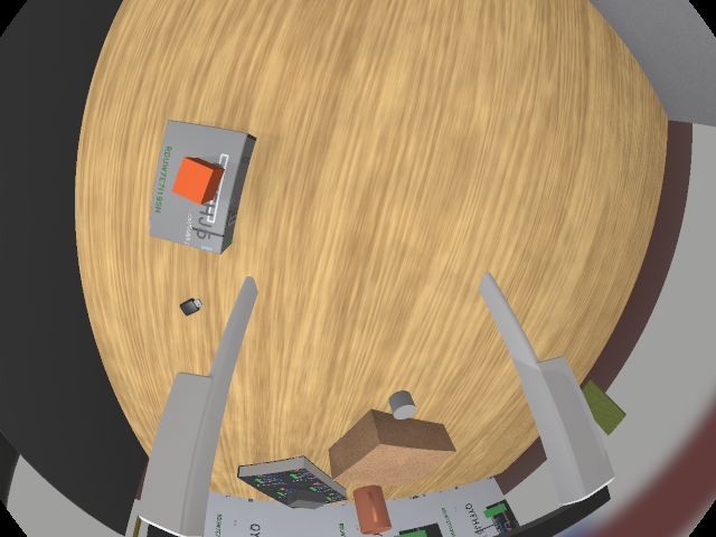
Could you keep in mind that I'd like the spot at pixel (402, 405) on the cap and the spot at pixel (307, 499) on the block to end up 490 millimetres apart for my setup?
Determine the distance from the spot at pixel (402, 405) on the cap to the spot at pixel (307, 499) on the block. Approximately 306 millimetres.
